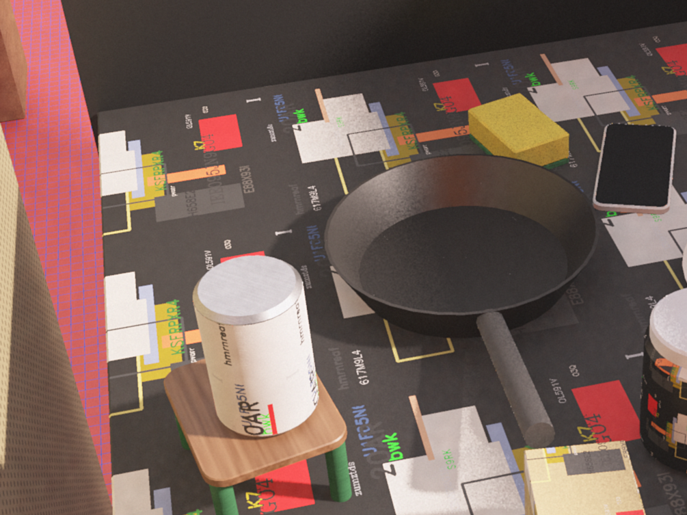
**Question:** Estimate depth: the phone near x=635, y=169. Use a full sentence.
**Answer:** The depth of the phone near x=635, y=169 is 1.29 meters.

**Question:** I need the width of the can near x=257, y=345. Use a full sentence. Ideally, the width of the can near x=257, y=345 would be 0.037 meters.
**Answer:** The can near x=257, y=345 measures 0.072 meters across.

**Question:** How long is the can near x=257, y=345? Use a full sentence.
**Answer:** The overall length of the can near x=257, y=345 works out to 0.126 meters.

